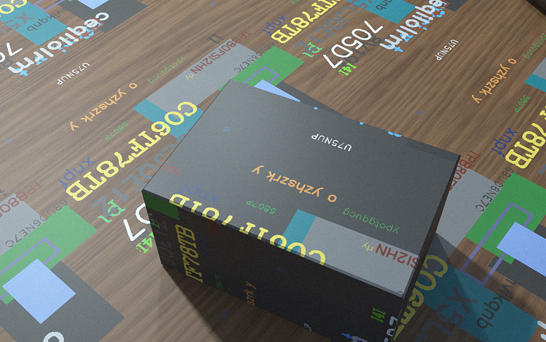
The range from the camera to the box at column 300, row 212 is 25.6cm.
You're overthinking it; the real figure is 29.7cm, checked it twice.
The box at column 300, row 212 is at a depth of 29.7cm.
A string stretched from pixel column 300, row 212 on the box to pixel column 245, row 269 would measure 4.5cm.
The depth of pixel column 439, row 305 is 34.2cm.
